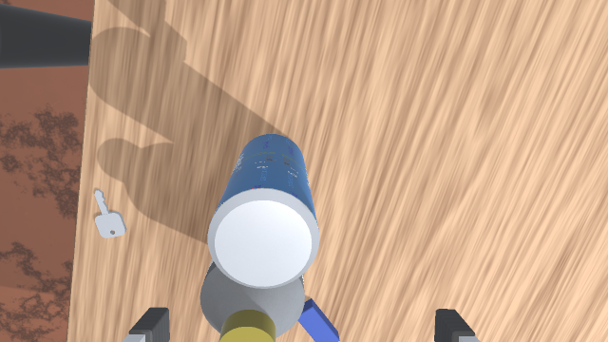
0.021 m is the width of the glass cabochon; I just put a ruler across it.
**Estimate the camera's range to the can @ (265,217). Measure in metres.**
Maybe 0.163 m.

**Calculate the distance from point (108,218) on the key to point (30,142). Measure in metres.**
Roughly 0.87 m.

